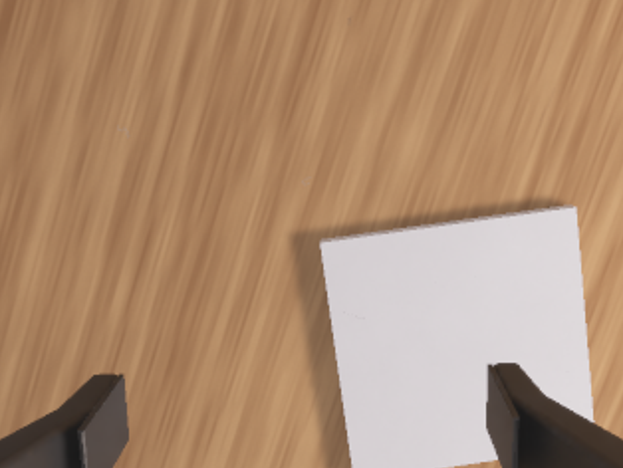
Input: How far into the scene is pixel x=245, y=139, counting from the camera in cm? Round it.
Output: about 26 cm
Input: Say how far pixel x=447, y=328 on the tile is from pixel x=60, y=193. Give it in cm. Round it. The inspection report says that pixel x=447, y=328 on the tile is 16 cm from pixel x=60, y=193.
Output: 16 cm
